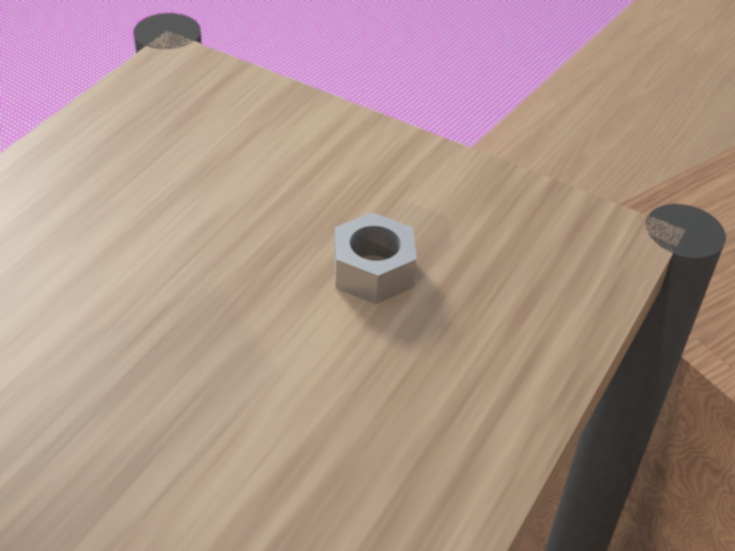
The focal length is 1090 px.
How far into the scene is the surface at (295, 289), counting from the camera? 26.5 cm.
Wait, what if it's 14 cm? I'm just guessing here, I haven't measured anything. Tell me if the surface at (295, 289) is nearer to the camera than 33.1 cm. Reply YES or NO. YES.
